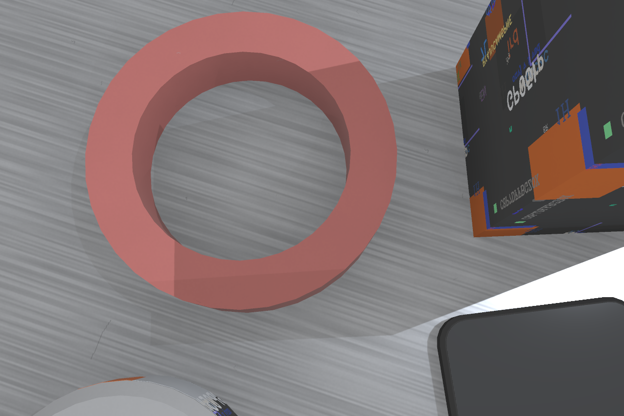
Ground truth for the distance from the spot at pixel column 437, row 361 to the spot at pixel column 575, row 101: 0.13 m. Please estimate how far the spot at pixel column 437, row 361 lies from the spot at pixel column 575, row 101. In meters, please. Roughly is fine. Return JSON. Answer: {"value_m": 0.13}
